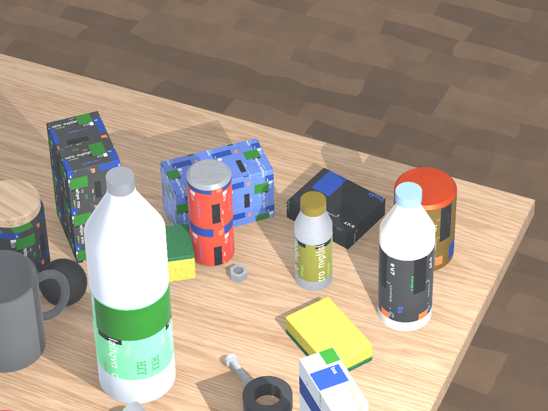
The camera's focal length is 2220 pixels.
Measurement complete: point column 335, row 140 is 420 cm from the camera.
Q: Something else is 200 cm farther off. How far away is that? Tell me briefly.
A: That comes to 620 cm.
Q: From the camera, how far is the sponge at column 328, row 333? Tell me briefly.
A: The sponge at column 328, row 333 sits 257 cm from the camera.
